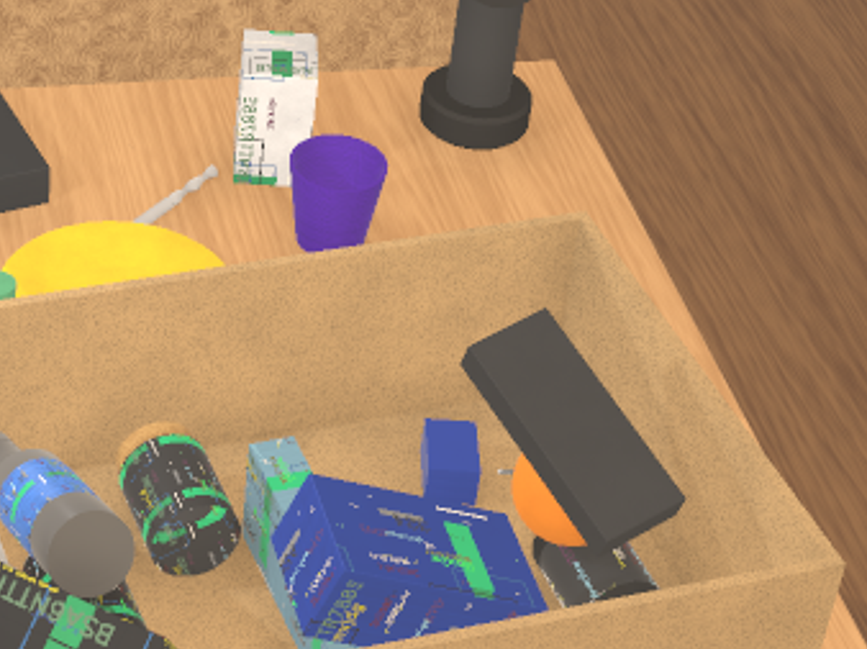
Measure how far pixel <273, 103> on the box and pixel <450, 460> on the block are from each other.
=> around 42 centimeters
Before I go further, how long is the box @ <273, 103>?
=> around 13 centimeters
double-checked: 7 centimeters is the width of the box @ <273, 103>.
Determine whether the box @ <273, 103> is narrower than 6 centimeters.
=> nope
